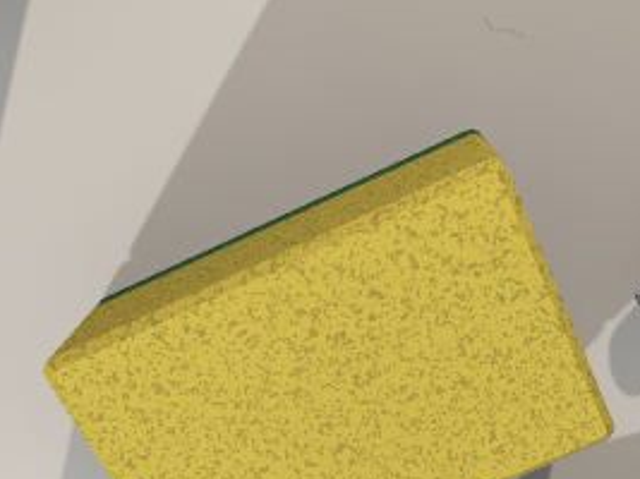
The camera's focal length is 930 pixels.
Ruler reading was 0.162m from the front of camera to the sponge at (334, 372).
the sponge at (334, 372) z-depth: 0.162m
